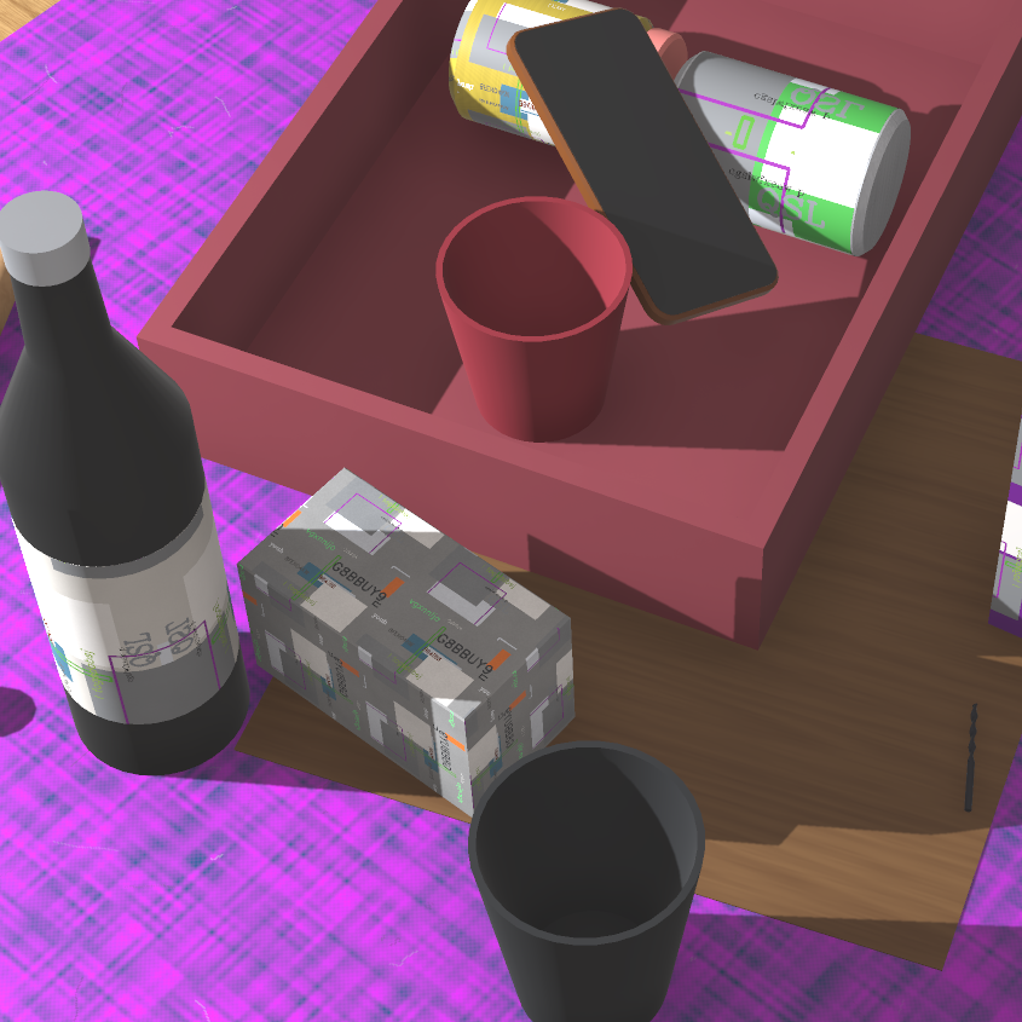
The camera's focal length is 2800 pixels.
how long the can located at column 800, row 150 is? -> 10.2 cm
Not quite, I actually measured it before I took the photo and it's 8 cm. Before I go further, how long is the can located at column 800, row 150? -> 8 cm
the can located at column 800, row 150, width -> 5.7 cm
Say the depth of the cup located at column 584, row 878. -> 88.8 cm
